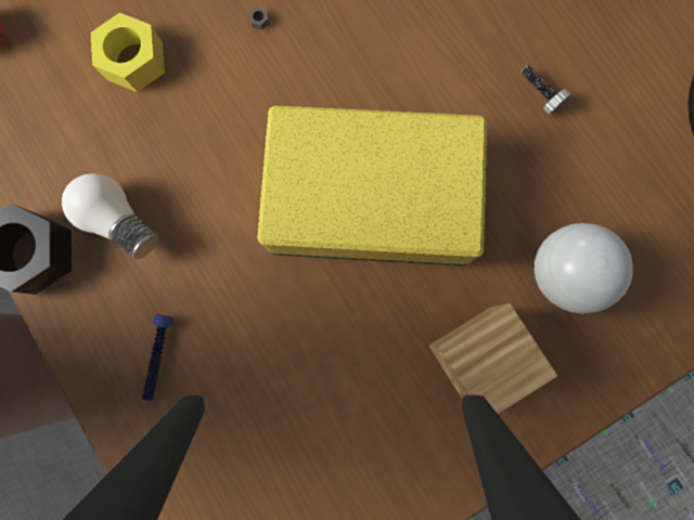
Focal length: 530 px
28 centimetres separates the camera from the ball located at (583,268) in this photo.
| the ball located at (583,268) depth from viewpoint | 28 centimetres |
